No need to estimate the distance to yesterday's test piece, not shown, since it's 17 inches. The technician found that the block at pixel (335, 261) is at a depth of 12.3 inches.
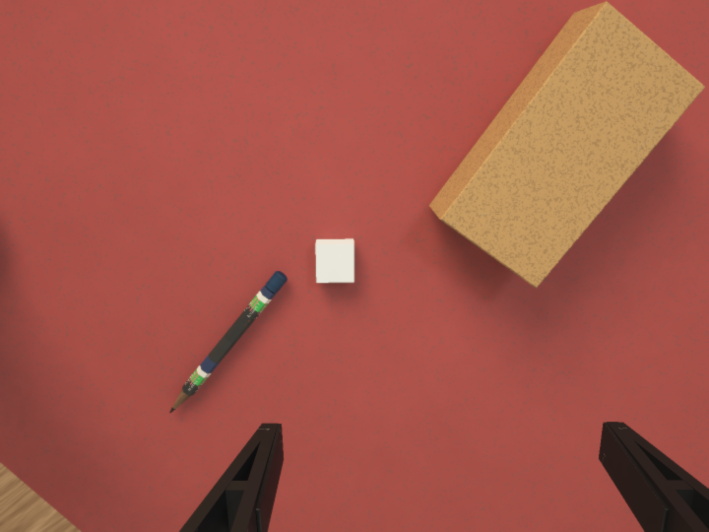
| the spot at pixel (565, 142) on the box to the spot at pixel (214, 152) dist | 7.1 inches |
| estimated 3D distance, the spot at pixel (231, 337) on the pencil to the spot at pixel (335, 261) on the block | 3 inches |
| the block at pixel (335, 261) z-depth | 12.3 inches |
